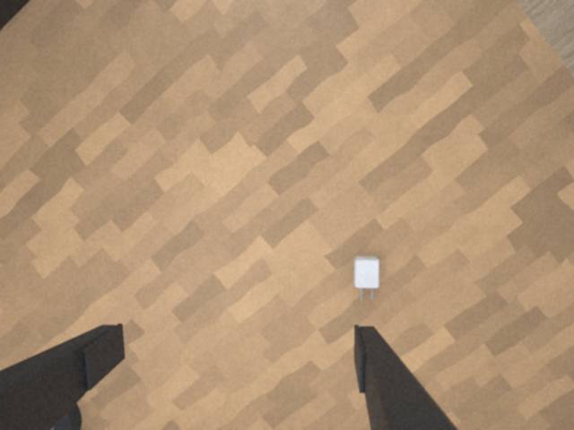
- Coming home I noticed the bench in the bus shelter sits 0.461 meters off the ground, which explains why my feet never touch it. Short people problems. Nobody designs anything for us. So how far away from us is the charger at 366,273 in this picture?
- The range from the camera to the charger at 366,273 is 0.383 meters.
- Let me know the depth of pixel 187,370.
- Pixel 187,370 is at a depth of 0.447 meters.
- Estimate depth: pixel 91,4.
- The depth of pixel 91,4 is 0.419 meters.
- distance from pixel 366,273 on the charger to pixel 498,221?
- The vector from pixel 366,273 on the charger to pixel 498,221 has a length of 0.167 meters.
